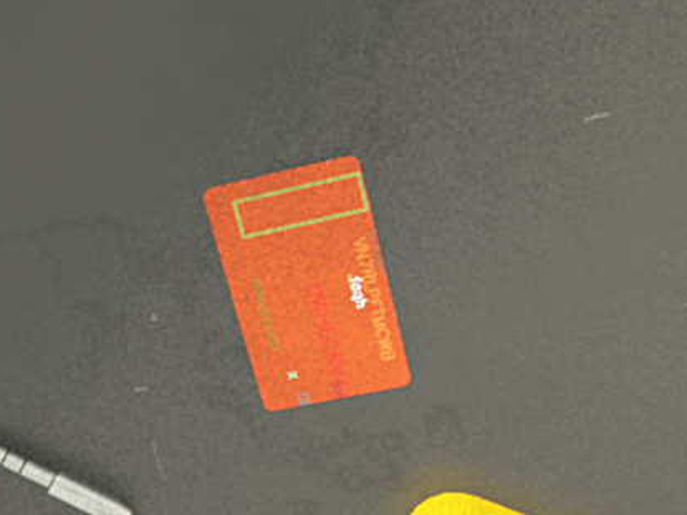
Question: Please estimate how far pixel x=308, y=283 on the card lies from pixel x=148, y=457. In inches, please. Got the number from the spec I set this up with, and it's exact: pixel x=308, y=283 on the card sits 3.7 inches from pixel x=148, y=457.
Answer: According to the information above, 3.7 inches.

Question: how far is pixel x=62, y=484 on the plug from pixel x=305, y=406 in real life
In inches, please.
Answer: I get 3.8 inches.

